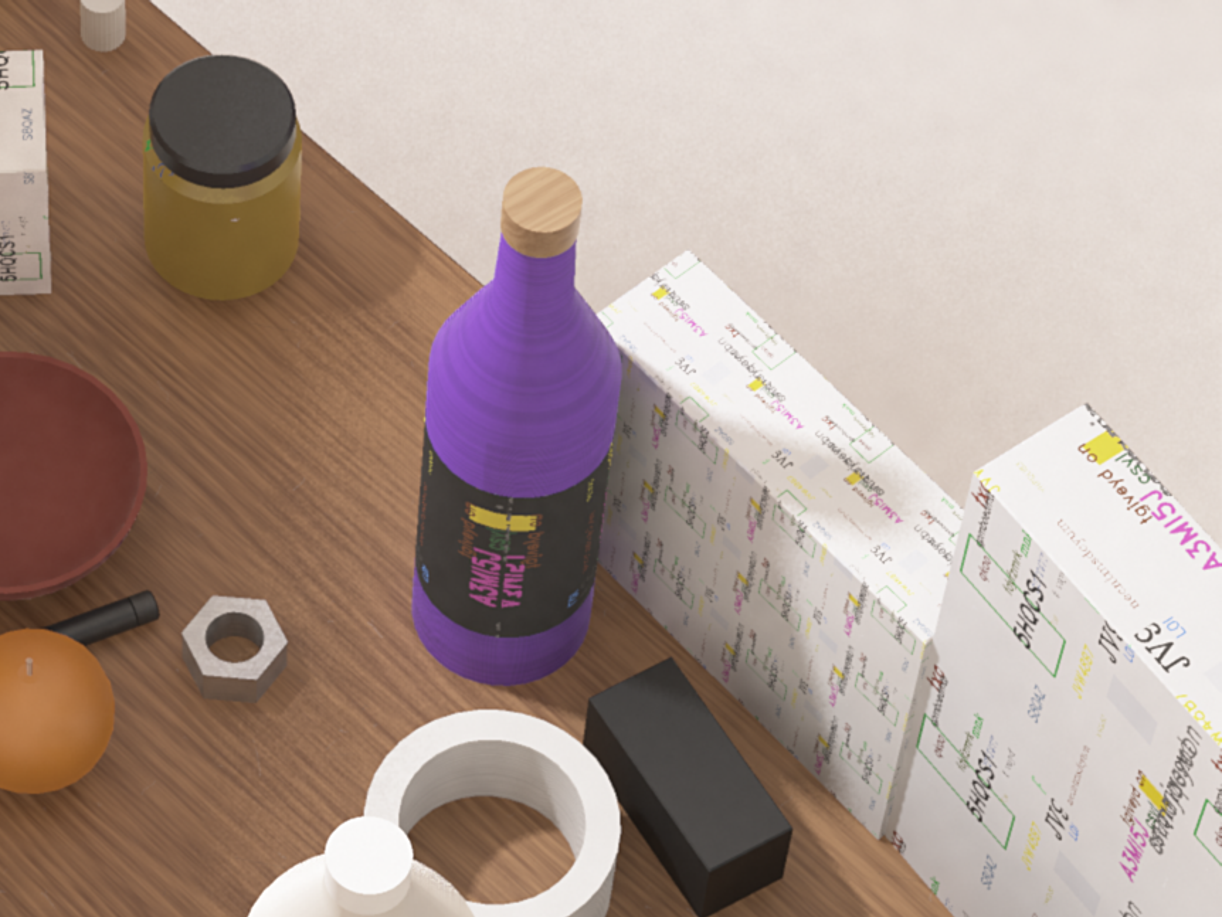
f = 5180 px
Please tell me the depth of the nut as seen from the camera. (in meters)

2.18

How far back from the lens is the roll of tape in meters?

2.13

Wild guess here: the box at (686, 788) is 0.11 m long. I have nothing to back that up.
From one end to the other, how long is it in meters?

0.1

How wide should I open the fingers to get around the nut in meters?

0.04

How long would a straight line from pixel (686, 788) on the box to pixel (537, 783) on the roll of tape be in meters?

0.06

